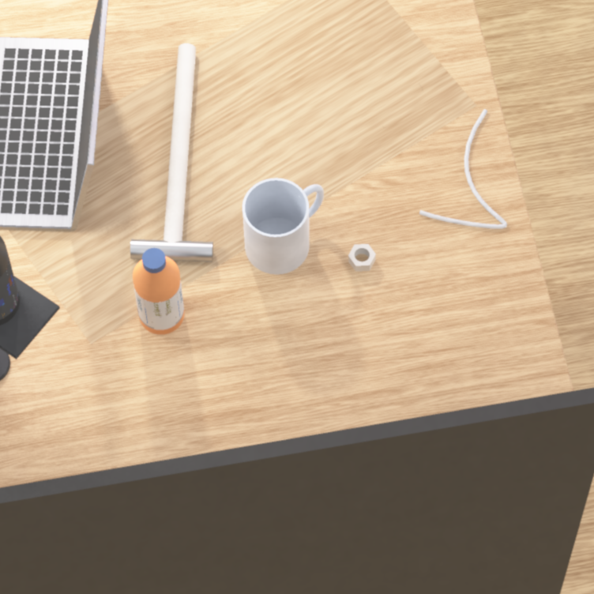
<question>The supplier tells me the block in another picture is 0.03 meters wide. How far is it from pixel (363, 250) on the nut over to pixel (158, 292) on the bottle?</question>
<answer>0.31 meters.</answer>
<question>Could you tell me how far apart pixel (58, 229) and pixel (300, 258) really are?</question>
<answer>0.33 meters.</answer>
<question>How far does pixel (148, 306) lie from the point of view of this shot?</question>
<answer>3.02 meters.</answer>
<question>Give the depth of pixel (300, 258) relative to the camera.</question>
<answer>3.12 meters.</answer>
